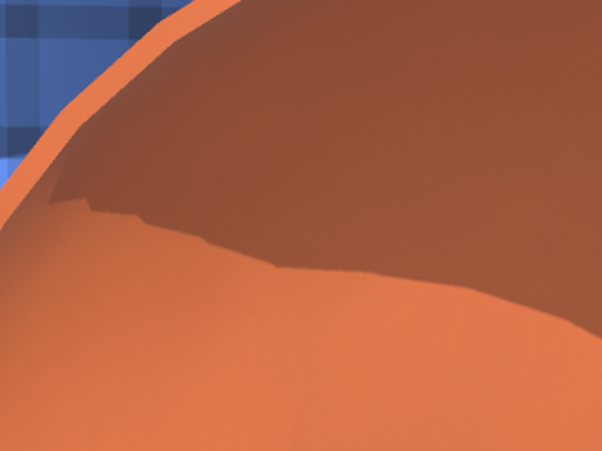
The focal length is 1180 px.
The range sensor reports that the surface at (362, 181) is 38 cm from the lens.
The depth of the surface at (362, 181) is 38 cm.
